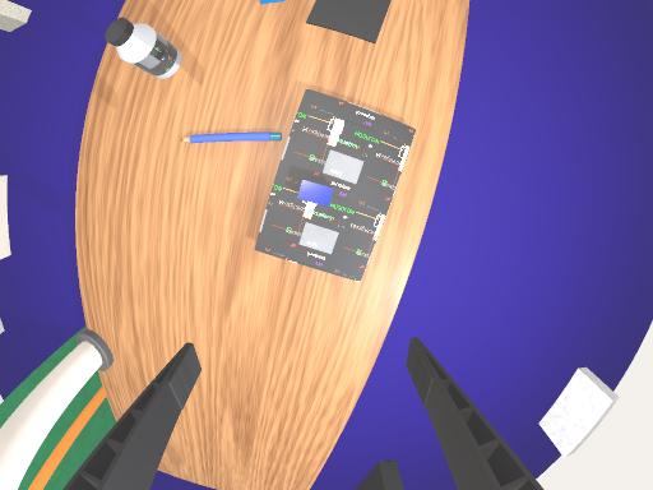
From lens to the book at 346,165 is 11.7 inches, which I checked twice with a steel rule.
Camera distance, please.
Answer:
I'll go with the given 11.7 inches.
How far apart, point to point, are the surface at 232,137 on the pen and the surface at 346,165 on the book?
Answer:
It comes to 5.5 inches.
